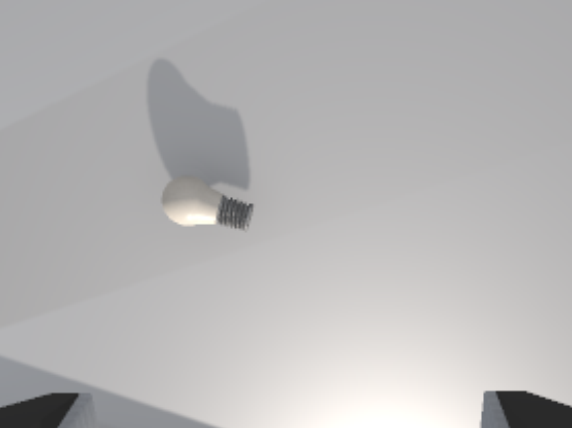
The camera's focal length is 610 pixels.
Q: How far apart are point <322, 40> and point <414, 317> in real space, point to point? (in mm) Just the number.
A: 120
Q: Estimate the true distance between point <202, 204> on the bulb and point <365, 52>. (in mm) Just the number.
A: 82
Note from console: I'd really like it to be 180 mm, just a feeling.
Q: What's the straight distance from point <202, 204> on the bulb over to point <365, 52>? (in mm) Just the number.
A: 82
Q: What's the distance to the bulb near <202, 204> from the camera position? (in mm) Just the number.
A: 237
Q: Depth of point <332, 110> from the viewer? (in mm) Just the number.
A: 237
